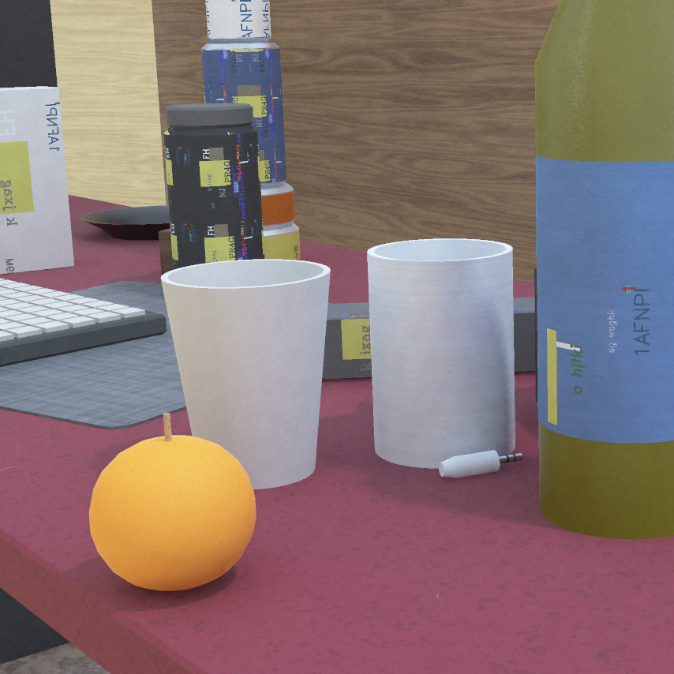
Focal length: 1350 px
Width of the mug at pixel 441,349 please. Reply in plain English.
Width-wise, the mug at pixel 441,349 comes in at 6.7 cm.
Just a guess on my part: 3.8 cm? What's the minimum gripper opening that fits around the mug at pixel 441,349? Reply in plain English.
The width across the mug at pixel 441,349 works out to 6.7 cm.
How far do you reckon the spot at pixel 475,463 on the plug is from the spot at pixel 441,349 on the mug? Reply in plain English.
Taking depth into account, the spot at pixel 475,463 on the plug and the spot at pixel 441,349 on the mug are 5.4 cm apart.
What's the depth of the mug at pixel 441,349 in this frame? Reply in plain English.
The distance between the lens and the mug at pixel 441,349 is 61.7 cm.
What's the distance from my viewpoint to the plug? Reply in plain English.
The plug has a depth from the camera of 61.4 cm.
